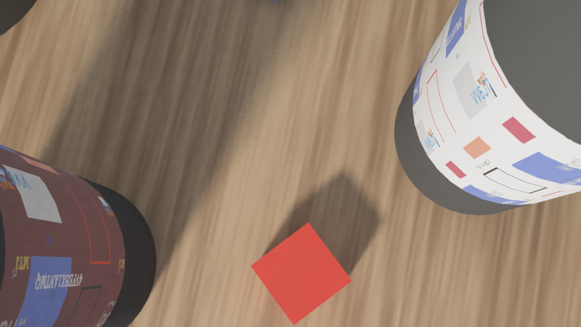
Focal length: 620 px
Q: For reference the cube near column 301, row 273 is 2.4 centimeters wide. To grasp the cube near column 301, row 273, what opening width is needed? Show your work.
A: Physical size = 2.4 cm (from the question)
So the width is 2.4 cm.
